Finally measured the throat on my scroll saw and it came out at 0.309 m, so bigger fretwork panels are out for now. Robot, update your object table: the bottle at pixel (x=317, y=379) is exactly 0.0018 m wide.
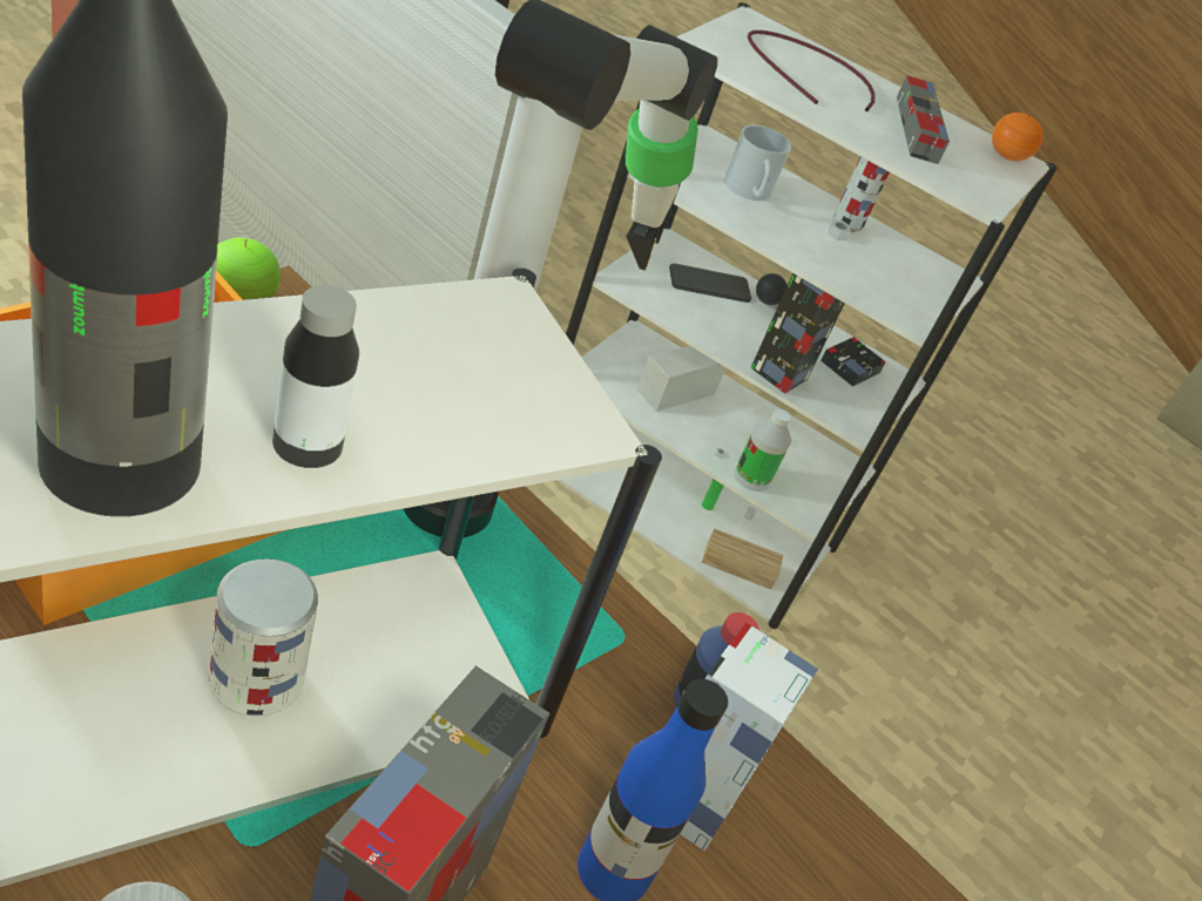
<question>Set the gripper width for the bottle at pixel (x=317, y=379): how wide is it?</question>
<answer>I think there's been a mix-up: it looks like 0.042 m, not 0.0018 m.</answer>
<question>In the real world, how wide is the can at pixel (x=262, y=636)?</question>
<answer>0.07 m.</answer>
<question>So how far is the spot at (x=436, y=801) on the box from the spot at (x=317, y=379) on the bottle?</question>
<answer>0.263 m.</answer>
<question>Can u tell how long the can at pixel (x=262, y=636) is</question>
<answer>0.124 m.</answer>
